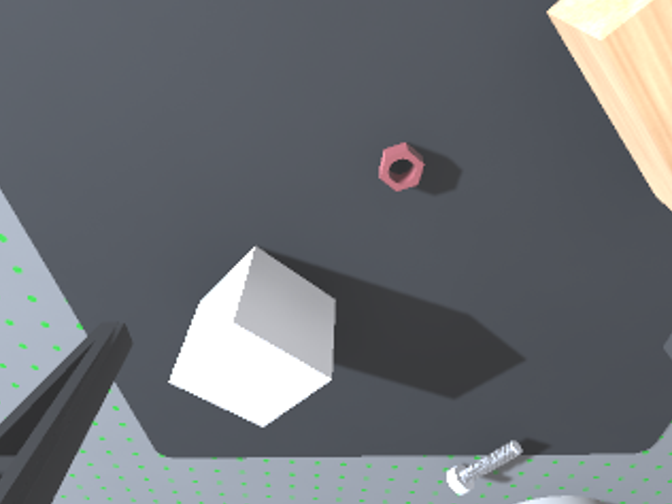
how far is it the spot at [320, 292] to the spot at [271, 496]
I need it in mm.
Approx. 194 mm
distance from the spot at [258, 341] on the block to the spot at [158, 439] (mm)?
Approx. 160 mm
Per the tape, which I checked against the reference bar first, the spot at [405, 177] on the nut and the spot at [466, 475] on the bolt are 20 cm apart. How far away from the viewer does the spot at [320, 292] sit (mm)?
Approx. 189 mm
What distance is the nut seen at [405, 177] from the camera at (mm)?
Approx. 155 mm
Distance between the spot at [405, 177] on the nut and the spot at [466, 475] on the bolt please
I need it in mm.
200 mm
